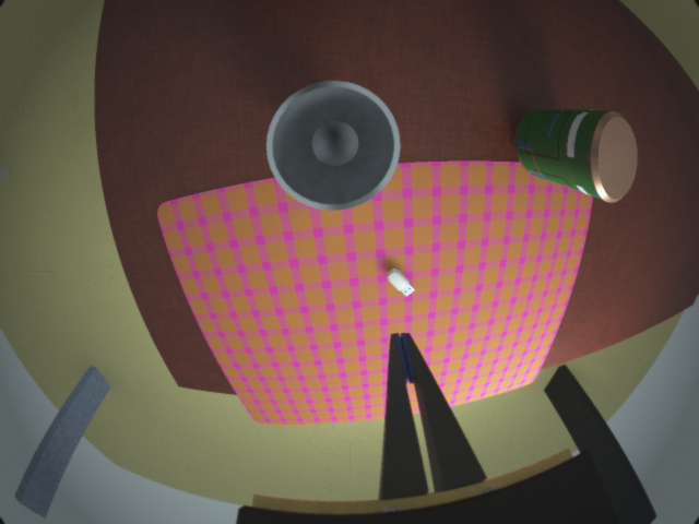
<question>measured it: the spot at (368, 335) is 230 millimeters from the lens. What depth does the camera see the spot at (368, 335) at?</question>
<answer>230 millimeters</answer>
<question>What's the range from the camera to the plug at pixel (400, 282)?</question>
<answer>198 millimeters</answer>
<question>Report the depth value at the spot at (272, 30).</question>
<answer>123 millimeters</answer>
